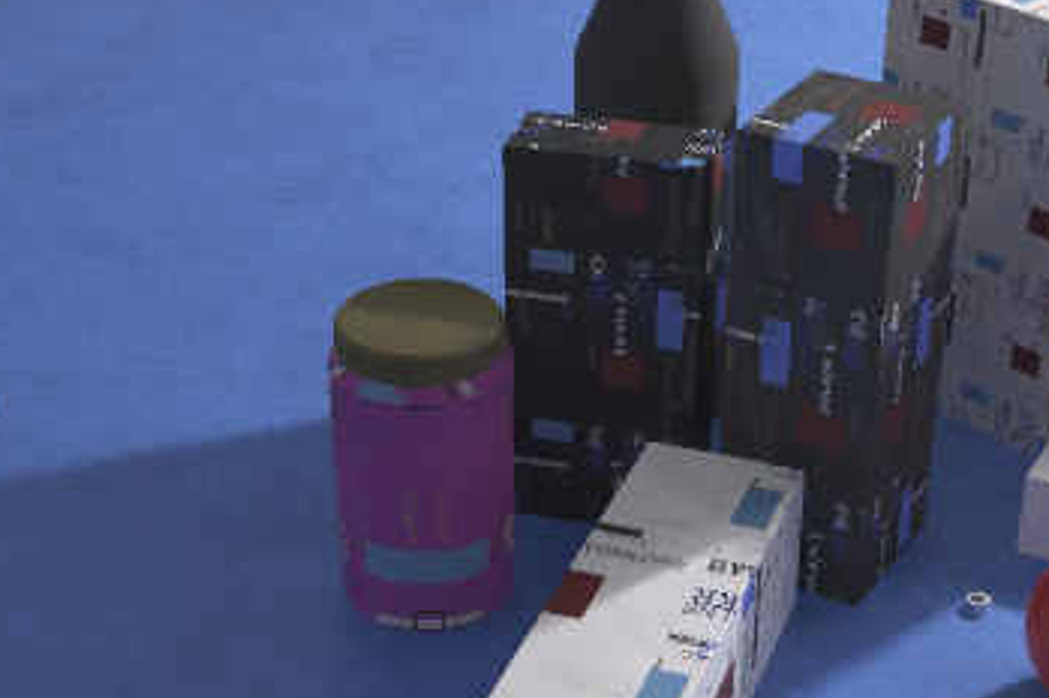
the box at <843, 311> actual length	8.7 inches
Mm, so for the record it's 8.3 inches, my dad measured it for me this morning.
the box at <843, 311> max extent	8.3 inches
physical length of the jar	5.6 inches
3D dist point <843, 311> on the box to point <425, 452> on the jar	6.7 inches
